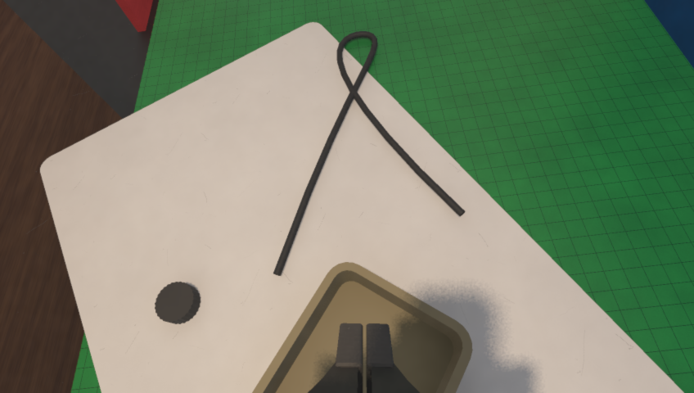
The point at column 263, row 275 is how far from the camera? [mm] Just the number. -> 311
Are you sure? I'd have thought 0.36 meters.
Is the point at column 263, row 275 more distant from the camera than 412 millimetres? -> No
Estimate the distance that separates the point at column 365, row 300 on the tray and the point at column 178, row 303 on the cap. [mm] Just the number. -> 153
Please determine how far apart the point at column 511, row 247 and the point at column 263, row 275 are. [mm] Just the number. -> 211
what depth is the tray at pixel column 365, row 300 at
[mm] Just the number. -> 291
